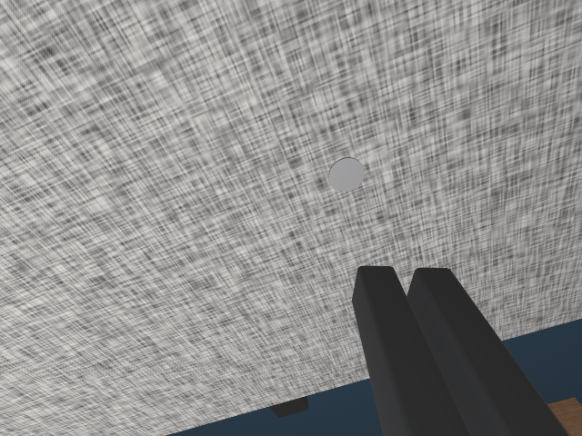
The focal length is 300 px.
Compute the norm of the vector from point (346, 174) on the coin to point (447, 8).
I'd say 107 mm.
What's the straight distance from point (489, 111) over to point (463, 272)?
roughly 145 mm
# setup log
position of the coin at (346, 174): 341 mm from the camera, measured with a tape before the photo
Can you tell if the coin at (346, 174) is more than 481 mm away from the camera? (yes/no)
No
